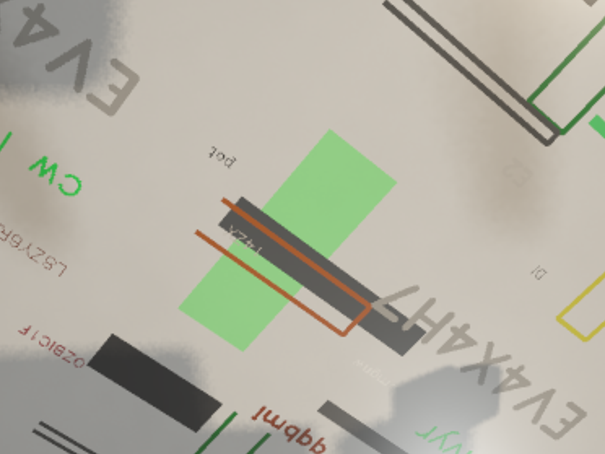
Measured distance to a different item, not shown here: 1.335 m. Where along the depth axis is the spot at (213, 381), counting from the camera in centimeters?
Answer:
13.5 centimeters
